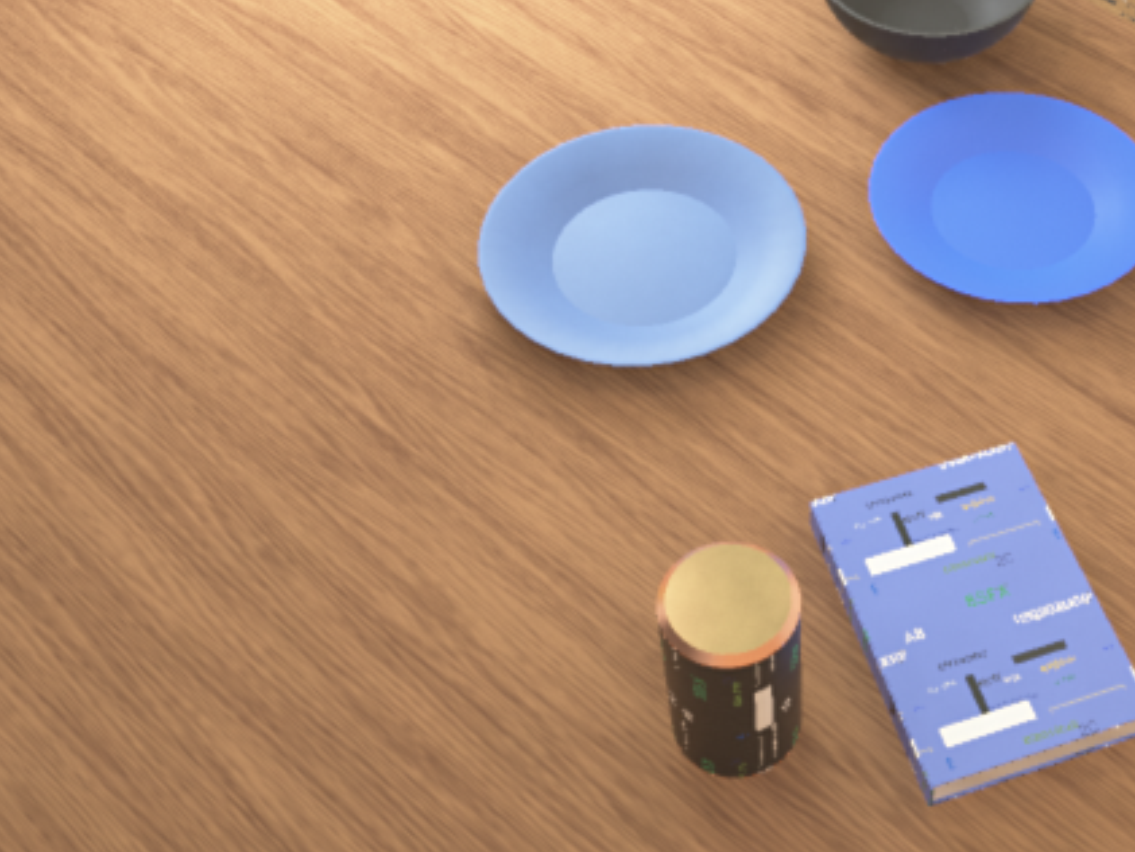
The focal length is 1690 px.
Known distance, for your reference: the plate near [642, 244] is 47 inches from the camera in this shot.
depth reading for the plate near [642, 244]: 47 inches.
